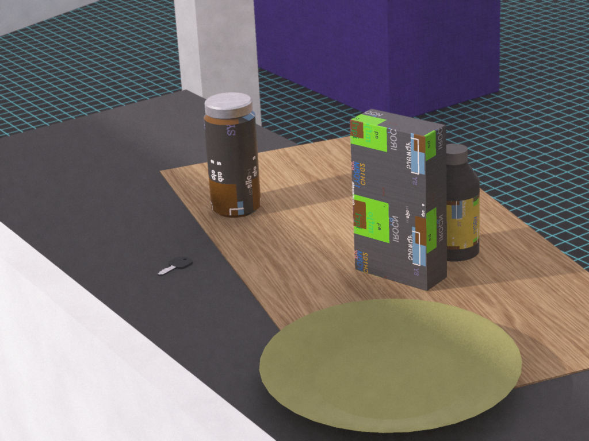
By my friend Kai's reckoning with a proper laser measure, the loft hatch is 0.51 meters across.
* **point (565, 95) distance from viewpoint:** 4.518 meters
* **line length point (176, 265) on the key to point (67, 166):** 0.362 meters
